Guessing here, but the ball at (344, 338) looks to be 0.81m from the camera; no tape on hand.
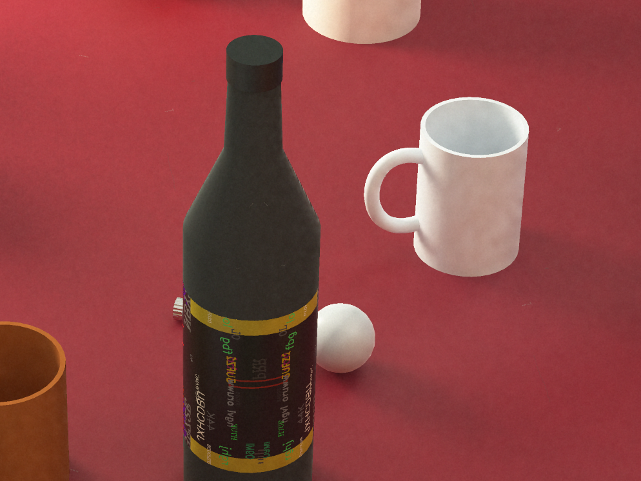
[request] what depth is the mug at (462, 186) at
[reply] About 1.75m
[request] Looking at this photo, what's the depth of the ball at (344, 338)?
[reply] About 1.68m
